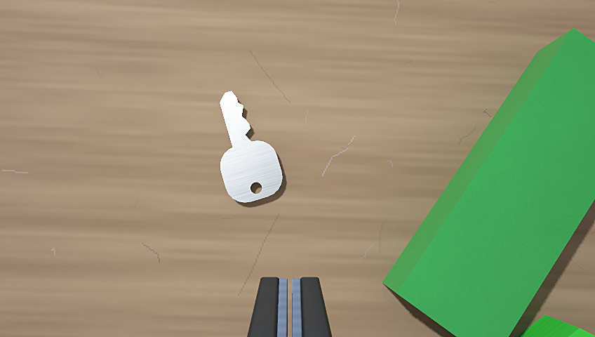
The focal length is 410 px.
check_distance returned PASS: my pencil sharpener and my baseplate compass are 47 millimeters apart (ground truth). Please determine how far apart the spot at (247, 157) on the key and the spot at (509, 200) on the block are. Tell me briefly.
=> It comes to 86 millimeters.
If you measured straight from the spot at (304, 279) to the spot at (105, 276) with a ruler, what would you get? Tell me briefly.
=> About 88 millimeters, straight-line.
